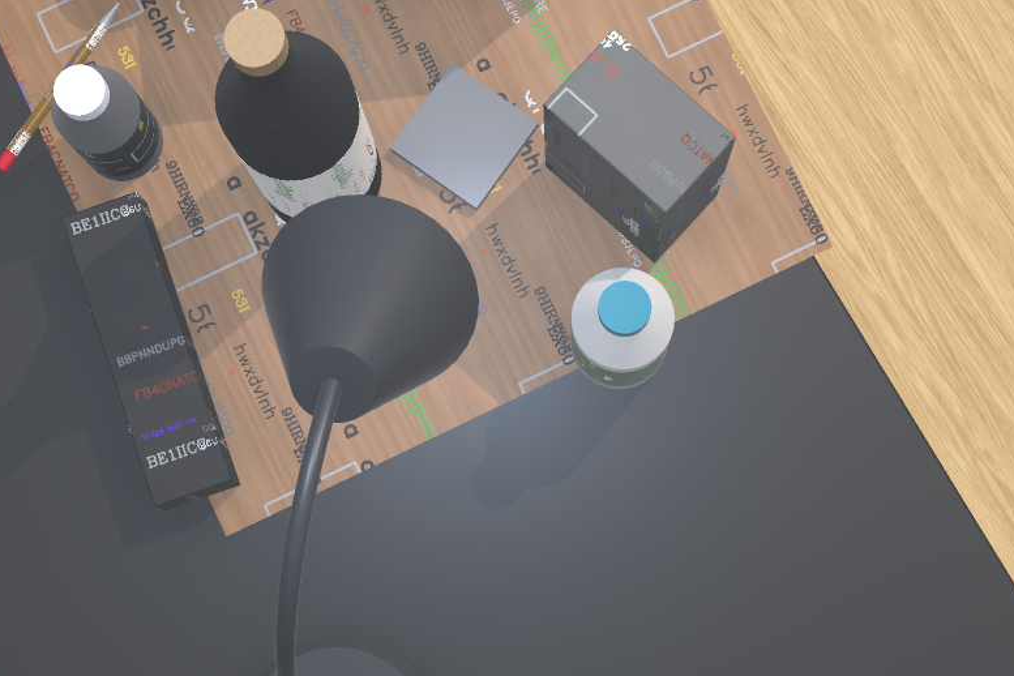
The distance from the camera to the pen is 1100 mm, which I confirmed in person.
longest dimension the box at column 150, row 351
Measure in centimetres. 15.4 cm end to end.
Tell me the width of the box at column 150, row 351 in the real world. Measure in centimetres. 4.2 cm
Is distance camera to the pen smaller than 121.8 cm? yes
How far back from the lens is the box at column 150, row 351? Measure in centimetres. 105.8 cm.
